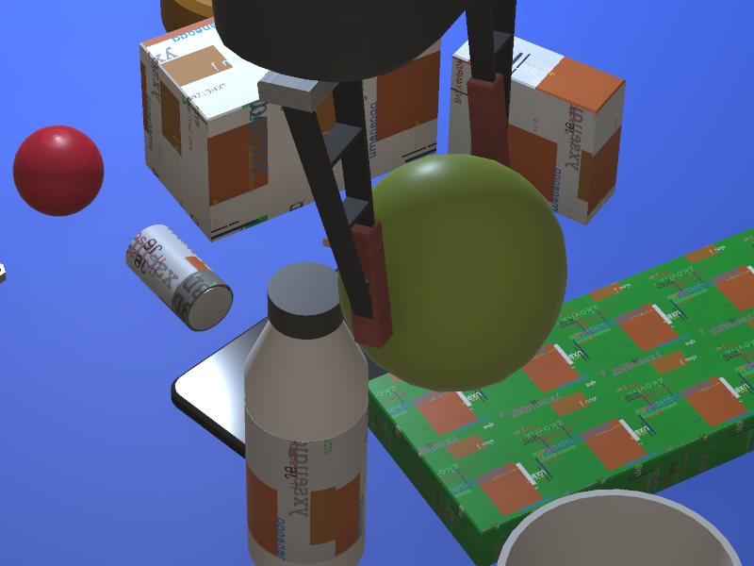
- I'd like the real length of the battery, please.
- 0.055 m
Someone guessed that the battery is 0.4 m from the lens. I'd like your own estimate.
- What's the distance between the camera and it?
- 1.255 m
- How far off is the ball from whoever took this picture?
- 1.29 m
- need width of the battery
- 0.026 m
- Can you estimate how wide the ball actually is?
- 0.042 m
